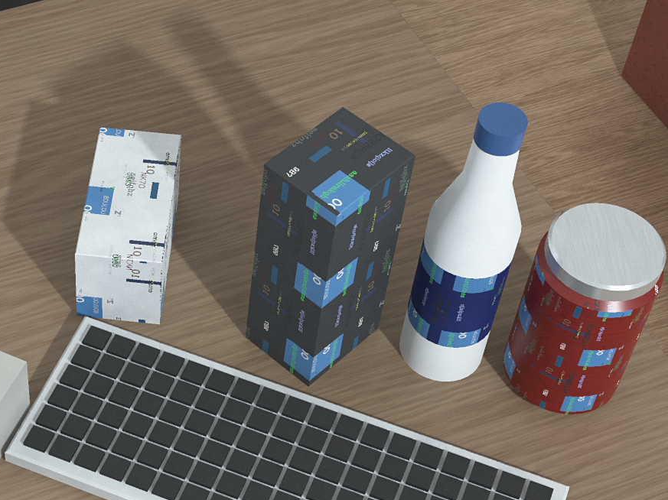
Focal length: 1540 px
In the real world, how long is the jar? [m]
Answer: 0.153
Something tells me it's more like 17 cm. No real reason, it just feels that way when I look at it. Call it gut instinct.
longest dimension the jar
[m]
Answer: 0.153
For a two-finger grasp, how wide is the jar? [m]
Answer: 0.08
